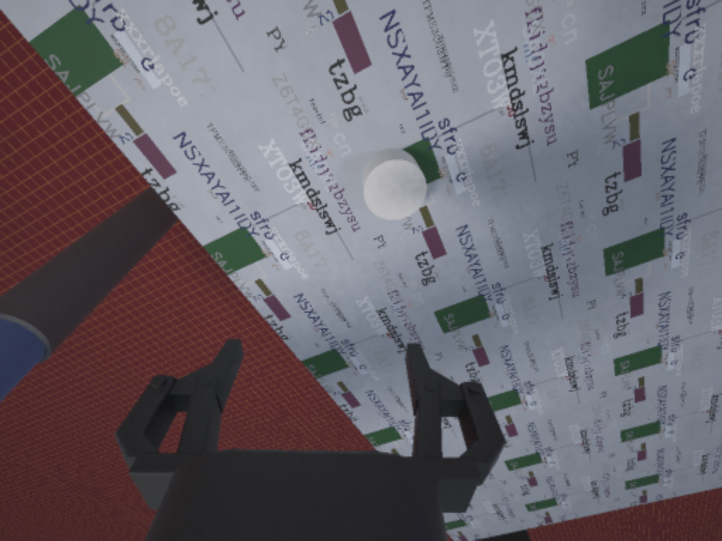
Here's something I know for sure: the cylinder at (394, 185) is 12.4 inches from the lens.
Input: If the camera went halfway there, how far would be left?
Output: 6.2 inches
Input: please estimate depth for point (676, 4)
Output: 11 inches
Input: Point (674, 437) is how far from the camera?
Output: 25.2 inches
